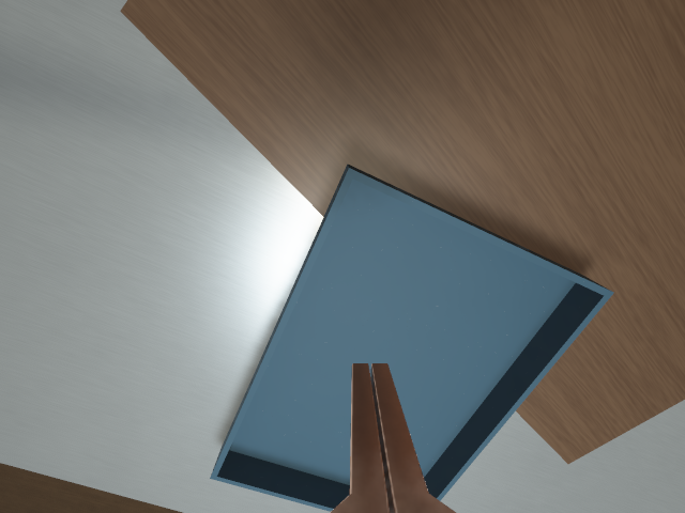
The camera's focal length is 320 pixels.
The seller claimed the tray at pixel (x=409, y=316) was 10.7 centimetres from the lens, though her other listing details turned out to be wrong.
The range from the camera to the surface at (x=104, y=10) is 15.7 centimetres.
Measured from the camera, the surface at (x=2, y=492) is 152.3 centimetres away.
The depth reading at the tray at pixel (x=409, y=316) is 21.7 centimetres.
